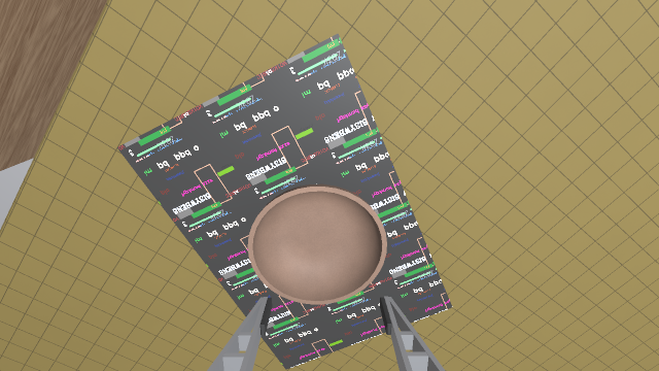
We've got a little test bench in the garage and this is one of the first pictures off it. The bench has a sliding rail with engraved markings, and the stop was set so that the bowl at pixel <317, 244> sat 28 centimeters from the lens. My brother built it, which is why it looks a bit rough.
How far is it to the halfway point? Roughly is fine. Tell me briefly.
That would be 14 centimeters.

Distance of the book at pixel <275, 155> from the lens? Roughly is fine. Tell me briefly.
Measured from the camera, the book at pixel <275, 155> is 25 centimeters away.

